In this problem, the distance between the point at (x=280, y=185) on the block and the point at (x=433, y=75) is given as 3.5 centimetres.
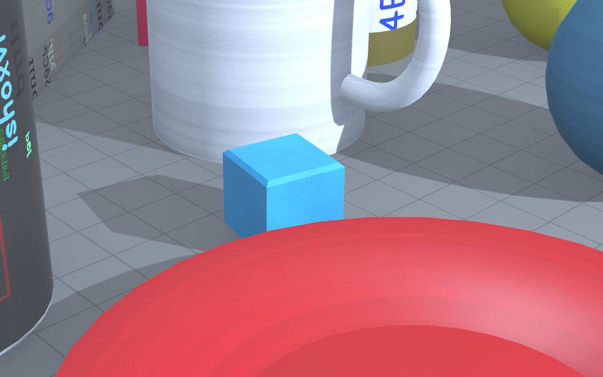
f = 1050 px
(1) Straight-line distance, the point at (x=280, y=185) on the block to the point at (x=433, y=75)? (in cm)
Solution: 3.5 centimetres.
